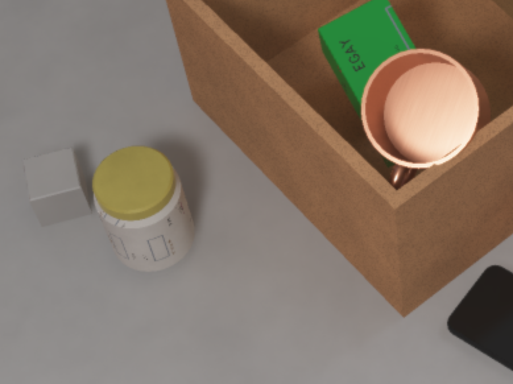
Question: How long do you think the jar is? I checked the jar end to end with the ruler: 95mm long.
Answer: 95mm

